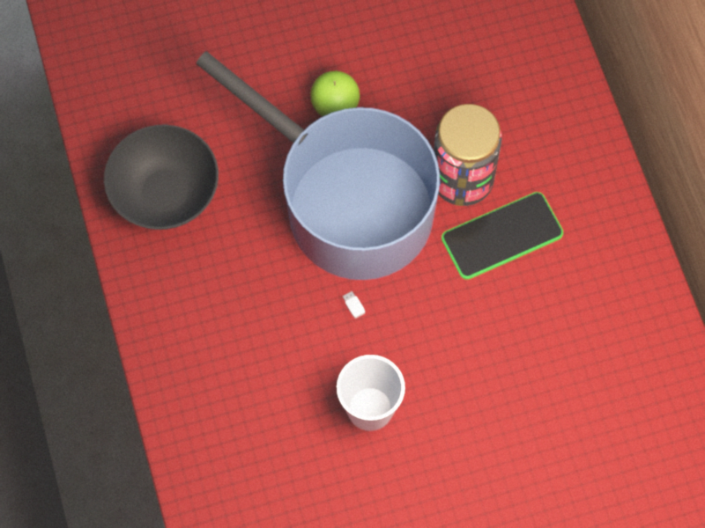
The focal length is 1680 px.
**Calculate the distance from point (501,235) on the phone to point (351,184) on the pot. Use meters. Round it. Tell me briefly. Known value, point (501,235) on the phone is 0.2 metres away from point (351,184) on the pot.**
0.2 metres

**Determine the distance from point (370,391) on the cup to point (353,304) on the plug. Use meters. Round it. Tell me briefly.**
Straight line: 0.1 metres.

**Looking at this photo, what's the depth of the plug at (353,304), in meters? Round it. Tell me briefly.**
That's 2.1 metres.

